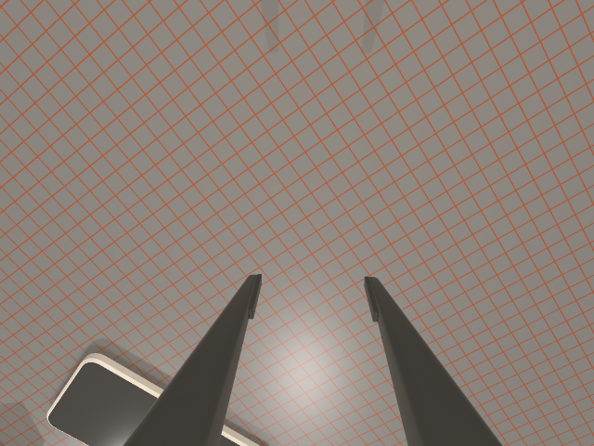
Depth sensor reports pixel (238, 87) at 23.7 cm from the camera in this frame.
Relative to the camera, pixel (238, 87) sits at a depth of 23.7 cm.
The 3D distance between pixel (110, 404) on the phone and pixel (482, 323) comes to 27.7 cm.
